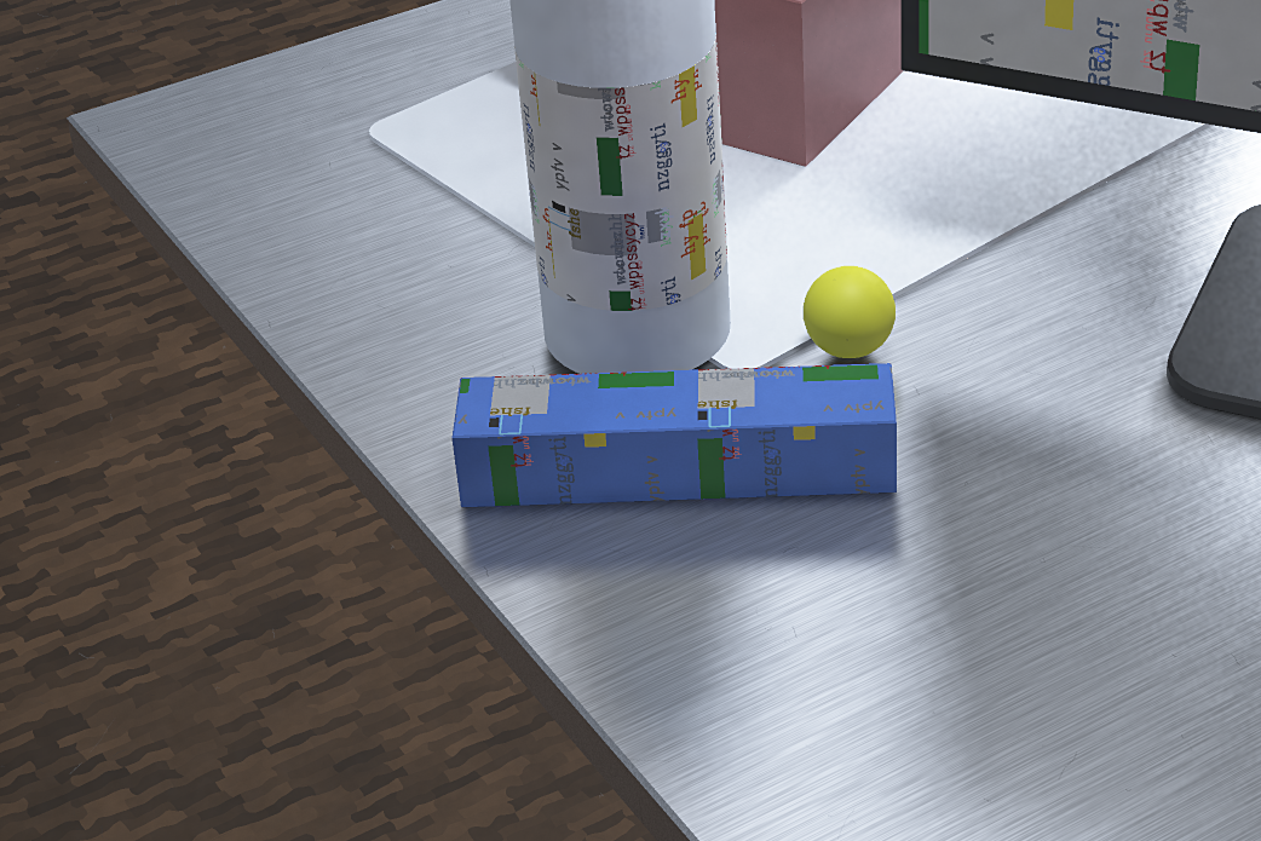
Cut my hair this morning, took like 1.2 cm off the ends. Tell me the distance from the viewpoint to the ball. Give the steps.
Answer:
Physical size ~ 4.2 cm
Edges: (802, 311), (894, 311)
Size in the image = 894 - 802 = 92 px
Focal length ~ 2620 px
Depth = focal length * physical size / size in the image = 2620 * 4.2 / 92 = 119.6 cm
